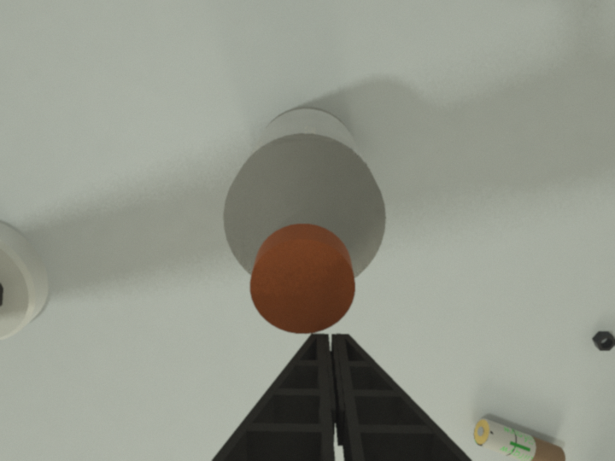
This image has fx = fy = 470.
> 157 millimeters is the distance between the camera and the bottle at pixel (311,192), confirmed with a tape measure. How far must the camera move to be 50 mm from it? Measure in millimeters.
107 mm
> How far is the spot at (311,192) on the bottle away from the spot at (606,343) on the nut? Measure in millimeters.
313 mm
